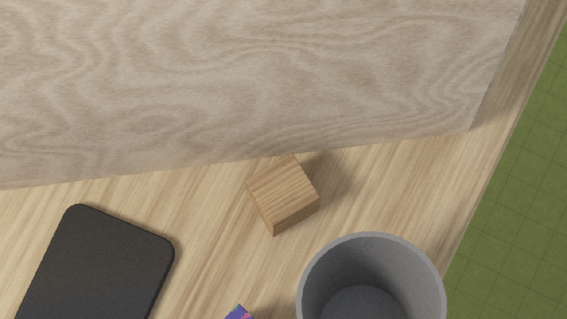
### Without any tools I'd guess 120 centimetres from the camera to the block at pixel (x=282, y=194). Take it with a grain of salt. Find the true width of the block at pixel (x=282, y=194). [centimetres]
3.6 centimetres

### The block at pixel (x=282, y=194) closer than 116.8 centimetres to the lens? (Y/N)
Y

